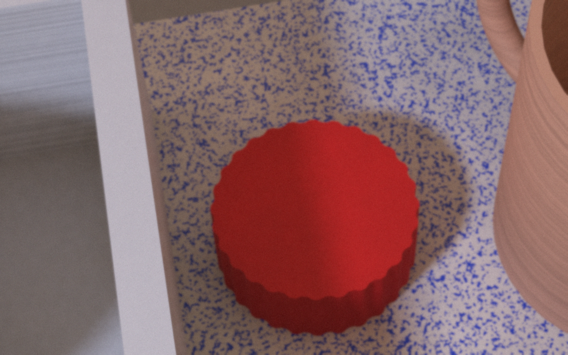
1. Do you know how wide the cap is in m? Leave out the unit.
0.059
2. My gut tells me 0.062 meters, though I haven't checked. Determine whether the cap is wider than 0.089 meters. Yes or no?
no
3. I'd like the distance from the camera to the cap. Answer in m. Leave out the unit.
0.389
